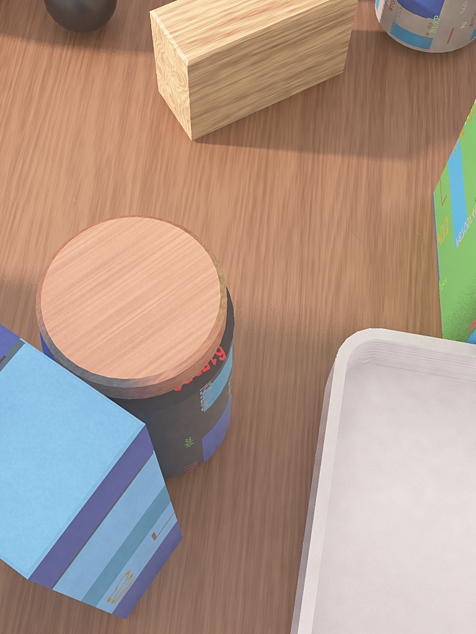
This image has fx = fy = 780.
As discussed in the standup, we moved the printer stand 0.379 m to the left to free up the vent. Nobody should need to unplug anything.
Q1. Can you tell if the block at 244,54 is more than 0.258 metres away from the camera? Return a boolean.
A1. true

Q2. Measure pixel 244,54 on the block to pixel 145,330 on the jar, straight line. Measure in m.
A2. 0.191 metres

